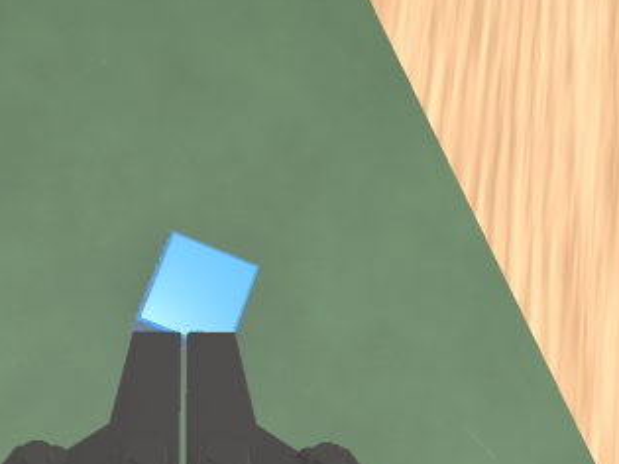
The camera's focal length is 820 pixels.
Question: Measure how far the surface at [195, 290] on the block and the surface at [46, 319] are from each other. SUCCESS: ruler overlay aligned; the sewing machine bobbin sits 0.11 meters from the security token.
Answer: 0.054 meters

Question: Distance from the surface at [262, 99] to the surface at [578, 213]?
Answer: 0.127 meters

